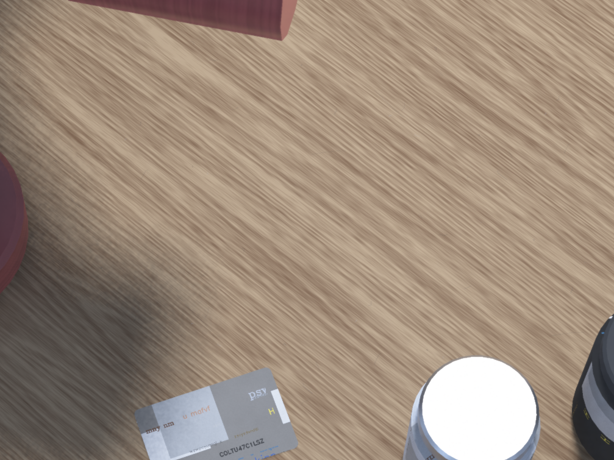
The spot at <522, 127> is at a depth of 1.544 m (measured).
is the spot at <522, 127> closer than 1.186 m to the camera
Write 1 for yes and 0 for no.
0
